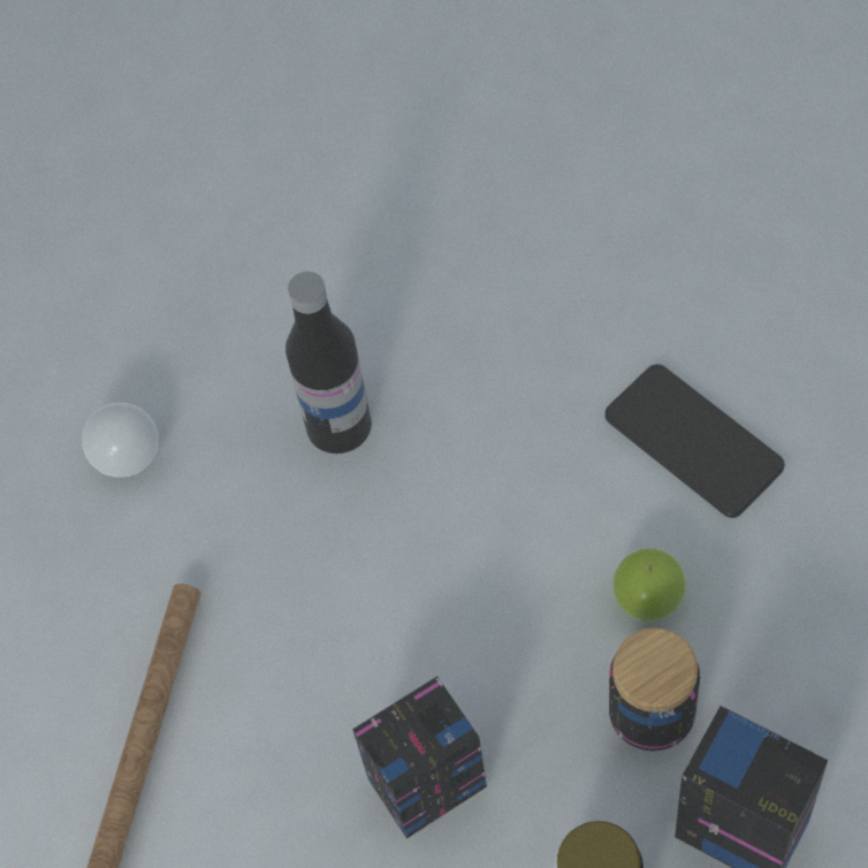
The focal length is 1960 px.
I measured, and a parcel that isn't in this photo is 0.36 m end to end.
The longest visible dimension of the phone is 0.16 m.
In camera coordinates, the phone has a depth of 1.76 m.
